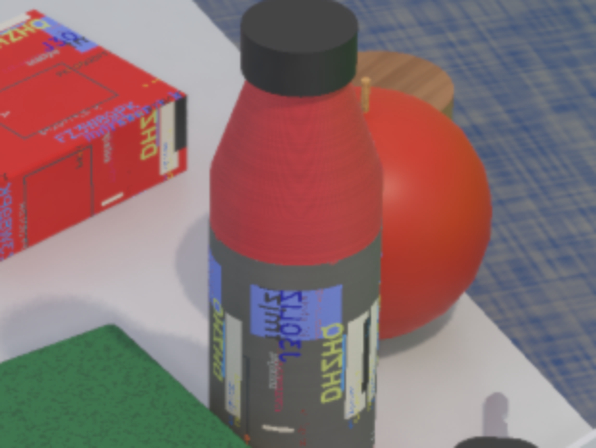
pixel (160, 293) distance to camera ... 1.042m
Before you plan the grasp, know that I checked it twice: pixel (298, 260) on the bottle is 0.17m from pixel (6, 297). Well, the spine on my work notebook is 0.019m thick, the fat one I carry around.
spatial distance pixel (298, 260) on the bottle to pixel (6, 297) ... 0.17m
